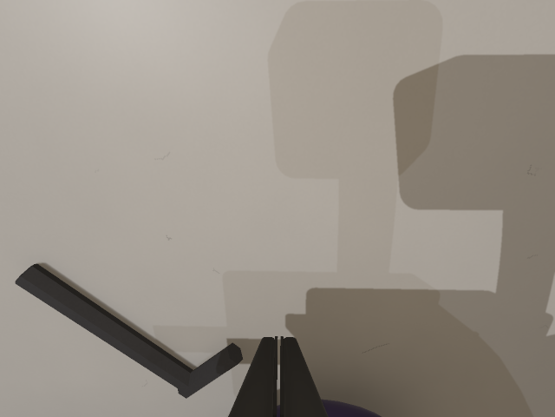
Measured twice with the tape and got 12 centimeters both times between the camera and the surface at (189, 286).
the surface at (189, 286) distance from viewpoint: 12 centimeters
